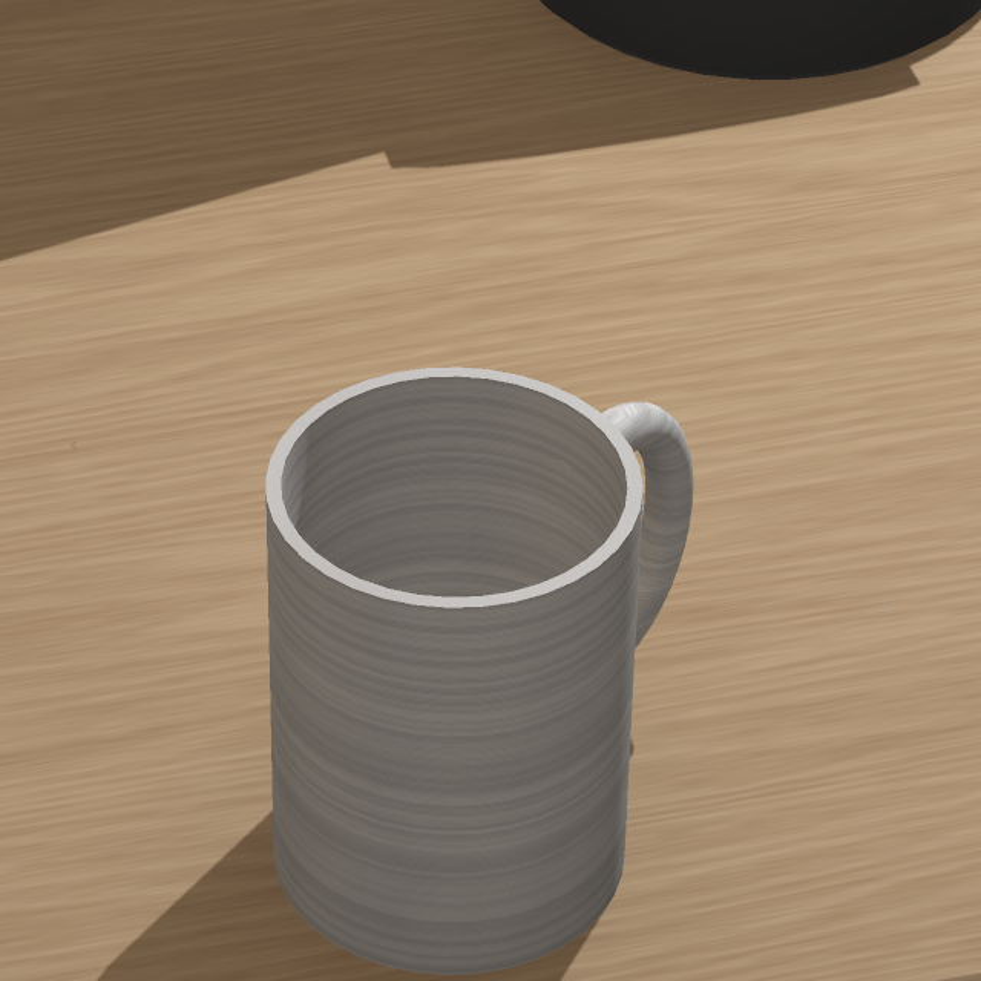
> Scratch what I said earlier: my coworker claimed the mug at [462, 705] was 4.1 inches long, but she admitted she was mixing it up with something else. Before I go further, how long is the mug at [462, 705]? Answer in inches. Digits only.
4.8
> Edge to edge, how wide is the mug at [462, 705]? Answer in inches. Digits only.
2.9
